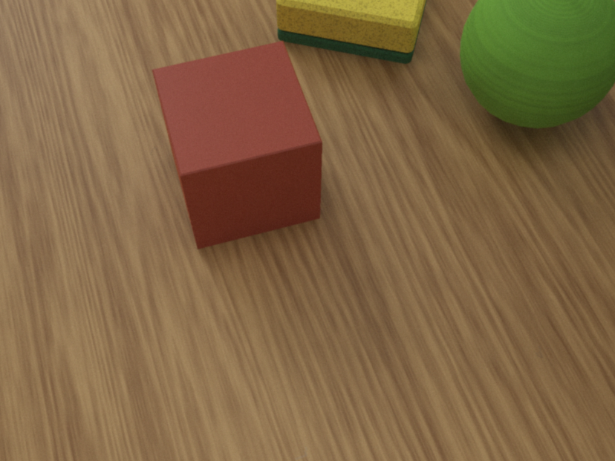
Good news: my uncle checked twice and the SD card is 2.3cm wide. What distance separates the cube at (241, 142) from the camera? Around 26.8cm
